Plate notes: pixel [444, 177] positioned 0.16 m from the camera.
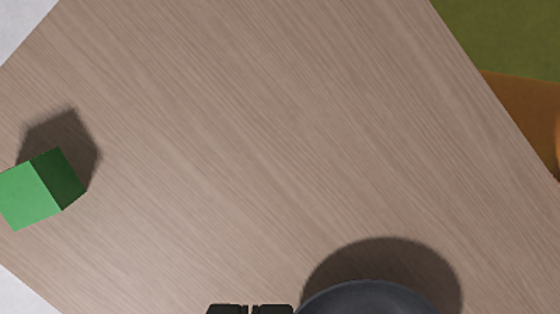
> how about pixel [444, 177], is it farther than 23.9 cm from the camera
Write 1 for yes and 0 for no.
0
